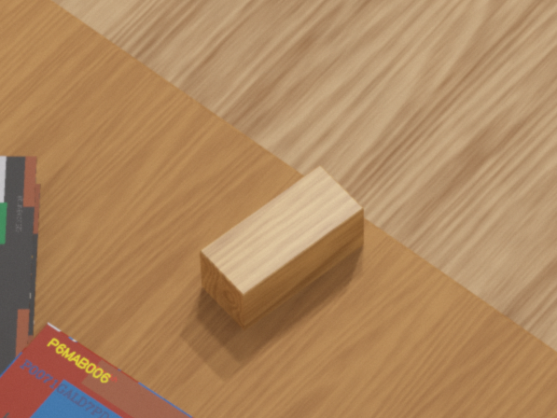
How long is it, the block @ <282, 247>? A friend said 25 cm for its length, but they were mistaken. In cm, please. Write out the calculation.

Distance ≈ 129.8 cm
Opposite edges: (212, 297), (351, 196)
Apparent span = √((351 − 212)² + (297 − 196)²) = 172 px
Focal length ≈ 3830 px
True span = distance × apparent span / focal length = 129.8 × 172 / 3830 = 5.8 cm
